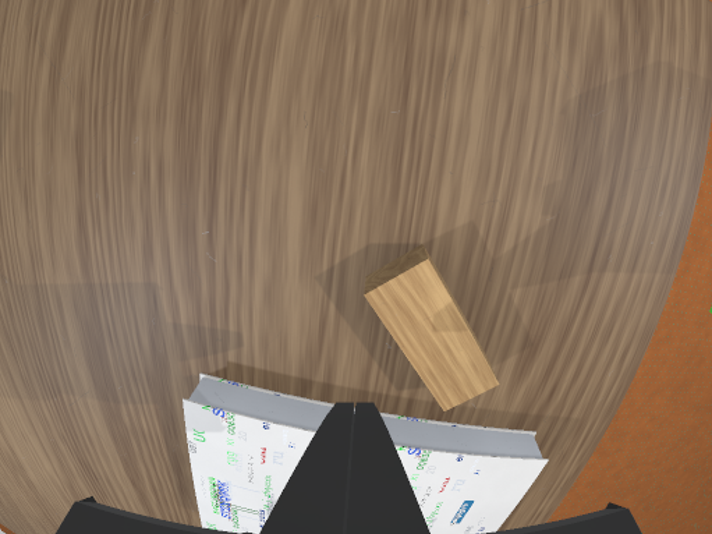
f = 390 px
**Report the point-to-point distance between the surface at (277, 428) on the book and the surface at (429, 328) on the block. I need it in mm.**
88 millimetres.

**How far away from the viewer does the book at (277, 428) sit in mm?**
171 millimetres.

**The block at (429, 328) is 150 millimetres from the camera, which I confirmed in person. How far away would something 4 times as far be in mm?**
600 millimetres.

